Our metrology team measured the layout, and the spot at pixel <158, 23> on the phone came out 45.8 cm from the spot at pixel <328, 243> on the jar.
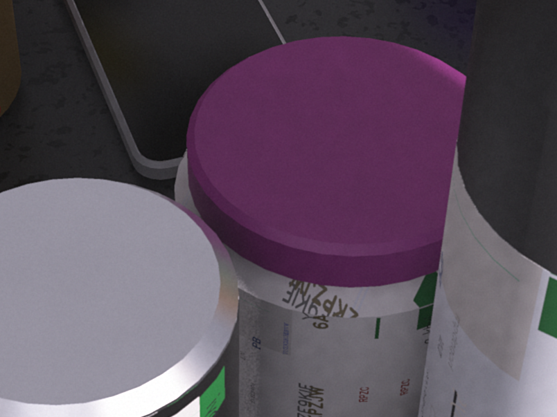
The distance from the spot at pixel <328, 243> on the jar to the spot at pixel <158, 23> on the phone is 45.8 cm.
